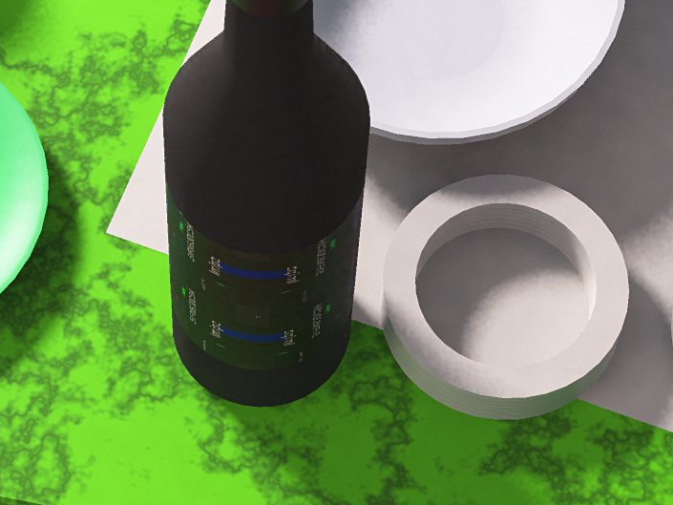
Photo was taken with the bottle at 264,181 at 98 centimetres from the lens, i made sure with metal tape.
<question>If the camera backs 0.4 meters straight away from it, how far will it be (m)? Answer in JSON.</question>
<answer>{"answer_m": 1.38}</answer>
